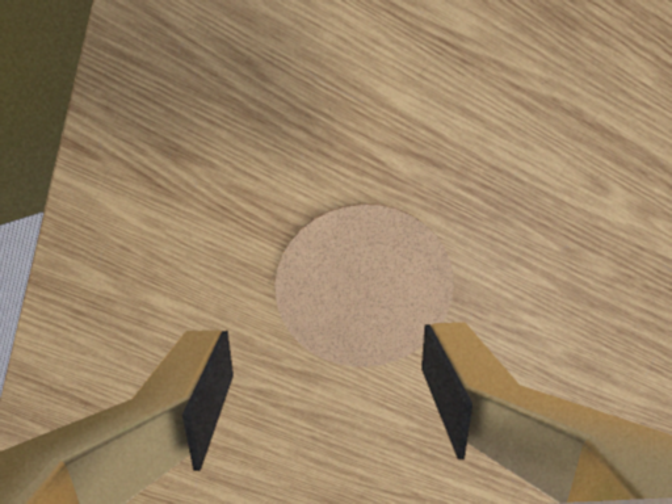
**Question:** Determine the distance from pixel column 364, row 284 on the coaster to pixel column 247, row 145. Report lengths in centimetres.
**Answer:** My estimate is 8.8 centimetres.

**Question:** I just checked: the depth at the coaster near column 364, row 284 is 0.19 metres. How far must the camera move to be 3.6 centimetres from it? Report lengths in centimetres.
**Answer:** That comes to 15.4 centimetres.

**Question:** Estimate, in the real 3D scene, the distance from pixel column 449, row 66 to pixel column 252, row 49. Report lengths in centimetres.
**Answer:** It comes to 8.6 centimetres.

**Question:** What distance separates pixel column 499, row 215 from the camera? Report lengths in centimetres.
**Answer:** That's 18.2 centimetres.

